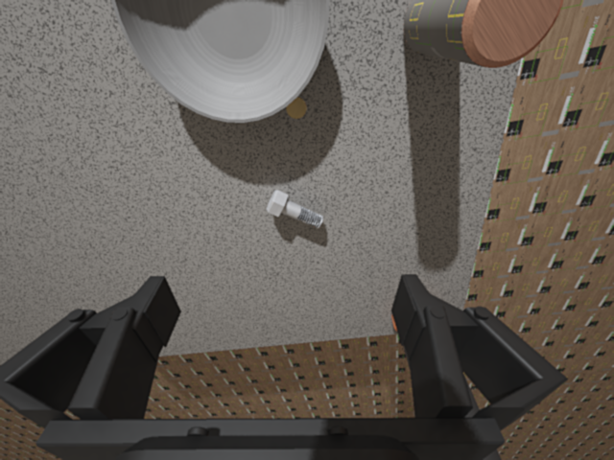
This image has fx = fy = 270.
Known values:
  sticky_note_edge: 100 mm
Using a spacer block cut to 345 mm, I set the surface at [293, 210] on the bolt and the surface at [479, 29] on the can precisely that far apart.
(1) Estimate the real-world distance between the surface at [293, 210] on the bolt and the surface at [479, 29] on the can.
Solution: 345 mm
